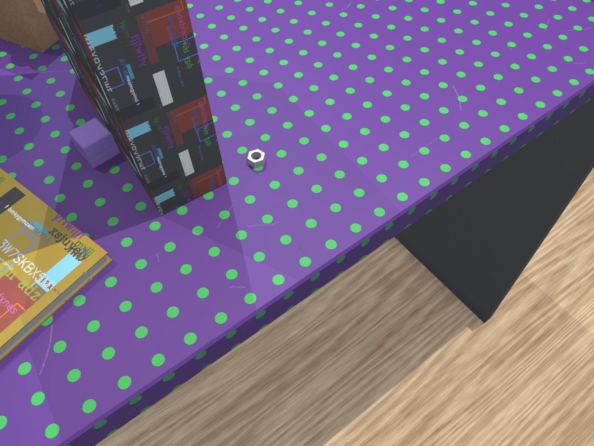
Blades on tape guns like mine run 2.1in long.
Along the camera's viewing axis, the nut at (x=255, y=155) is 16.2in out.
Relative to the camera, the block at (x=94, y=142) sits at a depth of 15.6in.
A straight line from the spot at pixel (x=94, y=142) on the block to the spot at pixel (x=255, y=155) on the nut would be 4.9in long.
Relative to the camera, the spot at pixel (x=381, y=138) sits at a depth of 16.6in.
